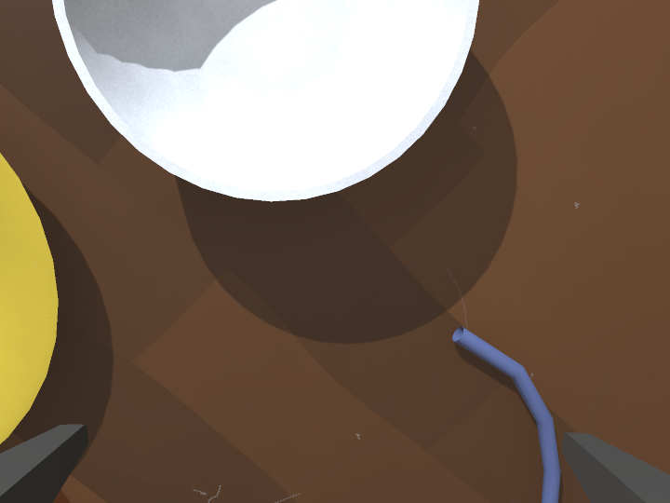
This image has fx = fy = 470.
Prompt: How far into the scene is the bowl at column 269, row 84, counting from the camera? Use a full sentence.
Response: Seen from the camera, the bowl at column 269, row 84 lies at a depth of 6.4 in.

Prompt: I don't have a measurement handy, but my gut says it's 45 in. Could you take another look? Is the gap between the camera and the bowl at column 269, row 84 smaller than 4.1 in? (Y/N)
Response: N

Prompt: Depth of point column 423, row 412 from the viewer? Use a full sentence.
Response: The z-distance from the camera to point column 423, row 412 is 7.7 in.

